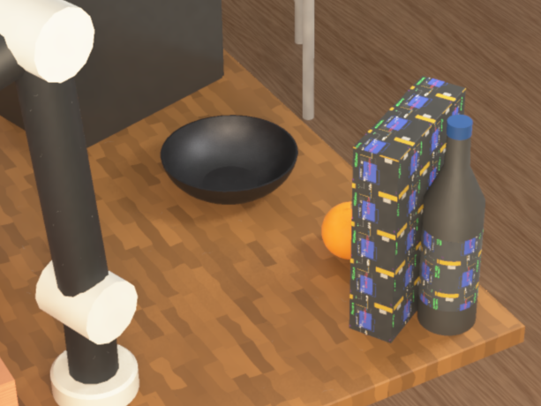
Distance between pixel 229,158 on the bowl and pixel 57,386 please 0.56m
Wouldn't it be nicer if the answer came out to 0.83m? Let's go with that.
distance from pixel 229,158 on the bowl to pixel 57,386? 0.56m
